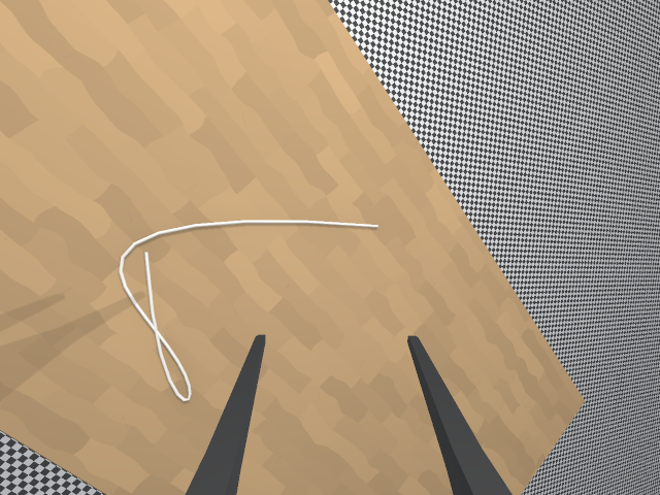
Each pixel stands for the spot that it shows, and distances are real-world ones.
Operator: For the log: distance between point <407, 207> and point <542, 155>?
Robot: 142.5 cm
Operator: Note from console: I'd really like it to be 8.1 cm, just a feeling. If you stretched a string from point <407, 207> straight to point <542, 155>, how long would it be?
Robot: 142.5 cm
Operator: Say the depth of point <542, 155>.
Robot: 155.3 cm
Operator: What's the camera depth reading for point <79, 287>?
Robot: 33.2 cm
